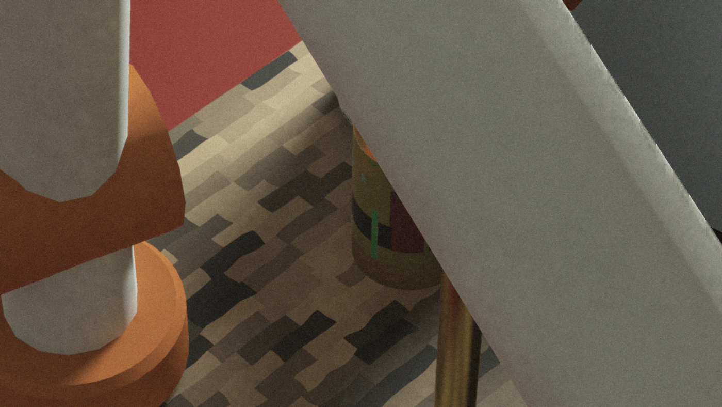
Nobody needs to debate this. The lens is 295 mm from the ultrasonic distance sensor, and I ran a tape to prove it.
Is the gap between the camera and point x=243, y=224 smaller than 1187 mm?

Yep.

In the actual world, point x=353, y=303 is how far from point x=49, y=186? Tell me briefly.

Straight-line distance, point x=353, y=303 to point x=49, y=186: 193 mm.

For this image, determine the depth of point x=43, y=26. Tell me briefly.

Measured from the camera, point x=43, y=26 is 737 mm away.

